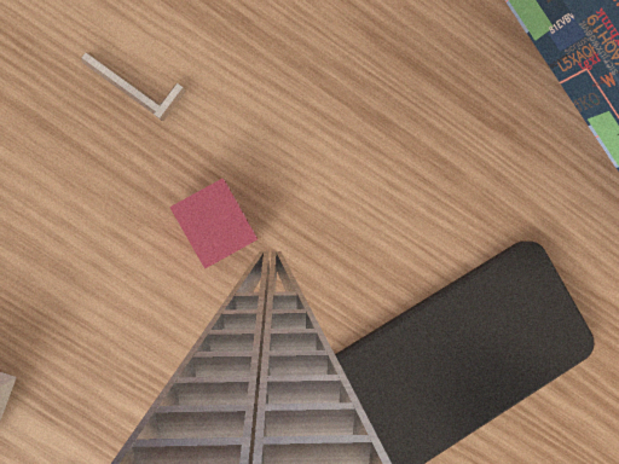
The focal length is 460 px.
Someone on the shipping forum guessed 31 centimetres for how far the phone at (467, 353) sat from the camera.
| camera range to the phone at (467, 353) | 23 centimetres |
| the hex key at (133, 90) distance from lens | 22 centimetres |
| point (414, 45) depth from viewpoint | 24 centimetres |
